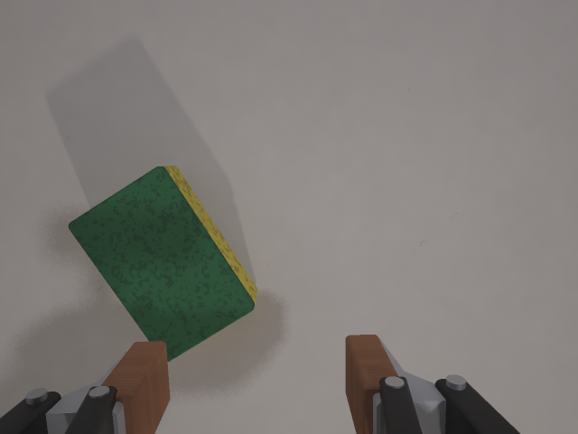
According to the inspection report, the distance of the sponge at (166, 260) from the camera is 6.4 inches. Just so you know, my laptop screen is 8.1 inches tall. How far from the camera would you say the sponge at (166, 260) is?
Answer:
6.4 inches
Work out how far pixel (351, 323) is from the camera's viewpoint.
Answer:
About 7.6 inches
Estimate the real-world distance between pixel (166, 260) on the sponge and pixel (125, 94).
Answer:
About 2.9 inches
